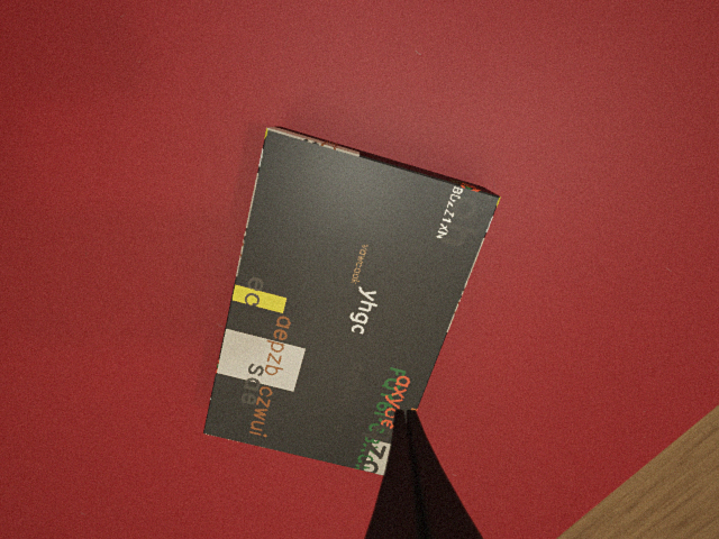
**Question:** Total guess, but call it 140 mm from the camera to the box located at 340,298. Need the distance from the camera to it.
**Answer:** 216 mm

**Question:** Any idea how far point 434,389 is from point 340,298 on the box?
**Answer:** 98 mm

